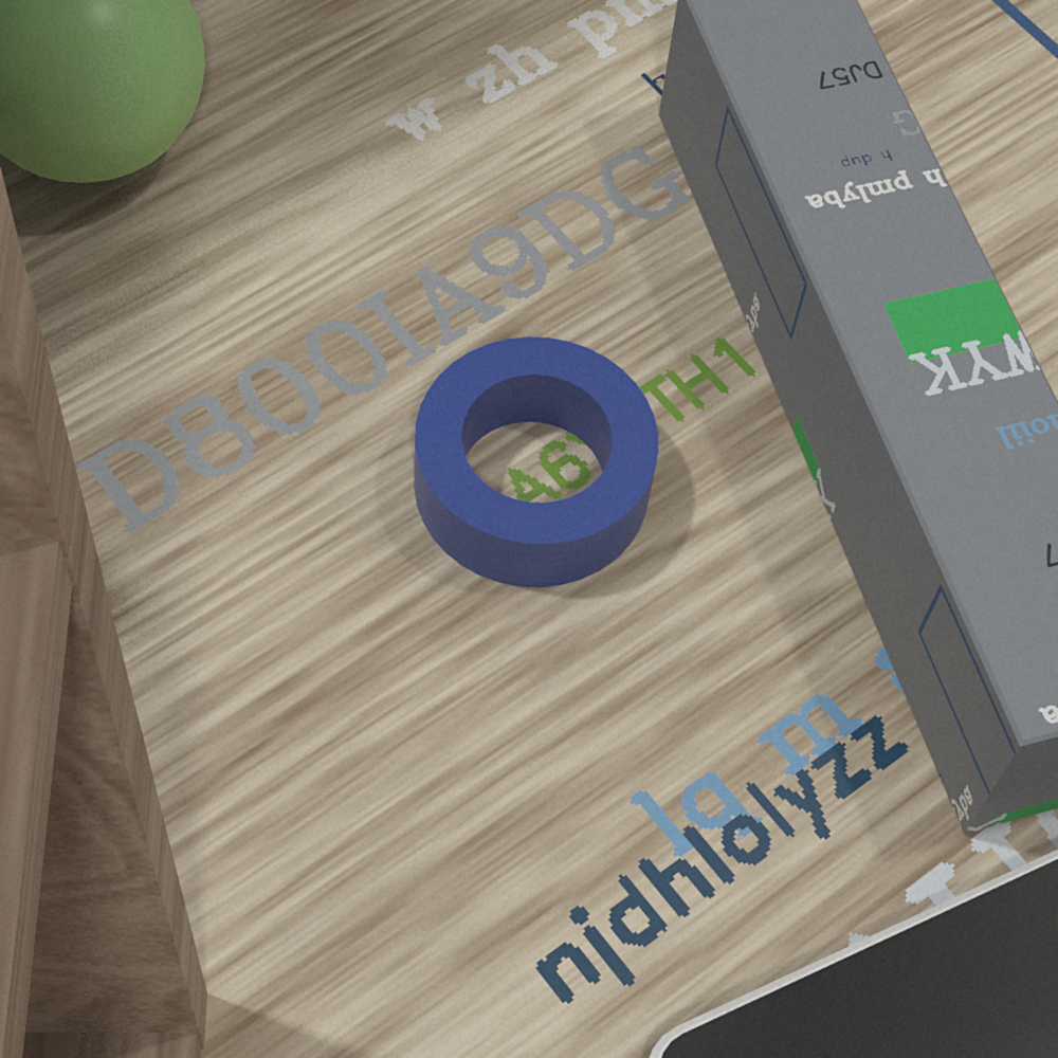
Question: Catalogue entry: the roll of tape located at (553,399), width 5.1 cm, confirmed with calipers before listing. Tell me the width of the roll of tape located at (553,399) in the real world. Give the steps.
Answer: Real size = 5.1 cm (your figure)
No estimate is needed, so the answer is 5.1 cm.
